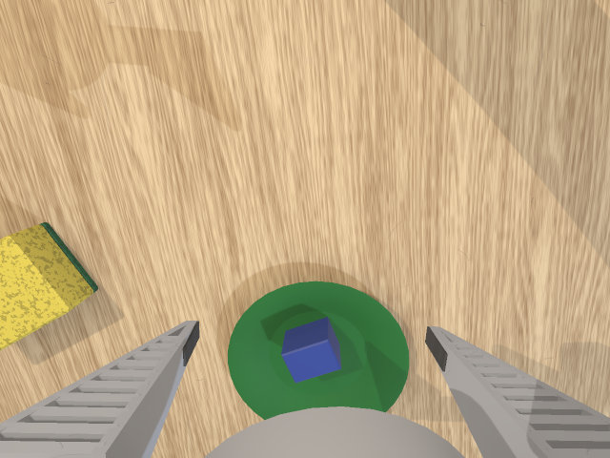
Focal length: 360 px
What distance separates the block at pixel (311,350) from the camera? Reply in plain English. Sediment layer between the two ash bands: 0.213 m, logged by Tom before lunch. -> The camera sees the block at pixel (311,350) at a depth of 0.279 m.
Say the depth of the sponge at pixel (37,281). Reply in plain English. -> The distance from the camera to the sponge at pixel (37,281) is 0.272 m.
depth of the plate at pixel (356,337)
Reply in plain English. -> The depth of the plate at pixel (356,337) is 0.314 m.
